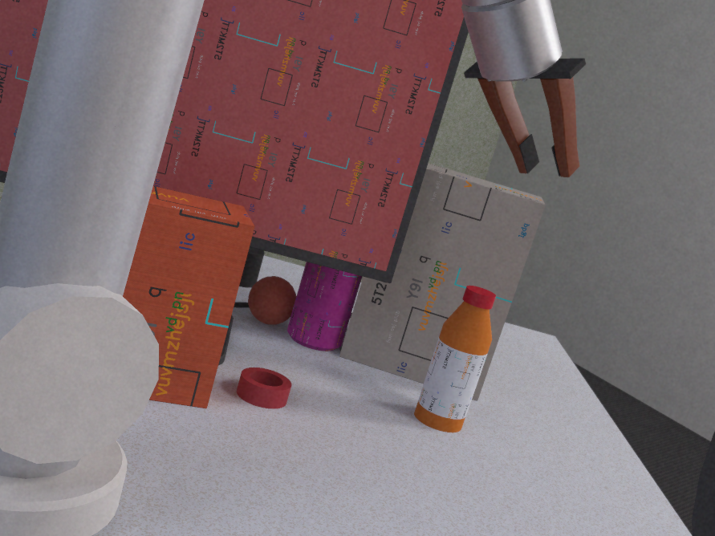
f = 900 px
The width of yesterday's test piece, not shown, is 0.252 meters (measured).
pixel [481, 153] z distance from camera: 4.594 meters
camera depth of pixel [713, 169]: 3.694 meters
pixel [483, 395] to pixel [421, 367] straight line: 0.084 meters
